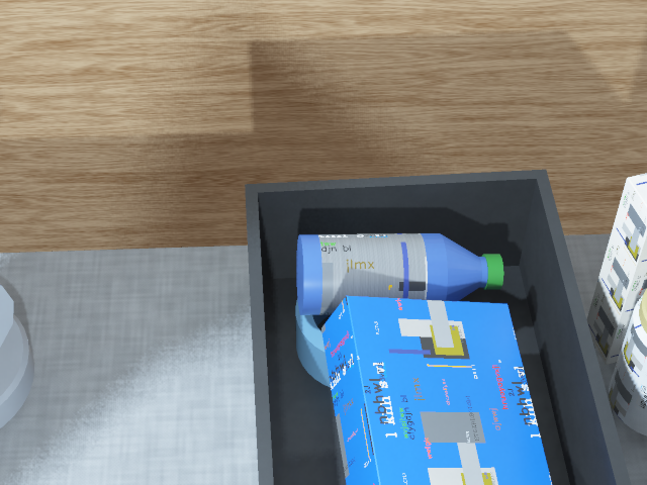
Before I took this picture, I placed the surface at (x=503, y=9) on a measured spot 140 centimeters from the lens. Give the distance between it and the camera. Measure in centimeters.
That's 140 centimetres.
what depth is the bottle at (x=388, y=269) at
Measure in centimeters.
101.3 centimetres.
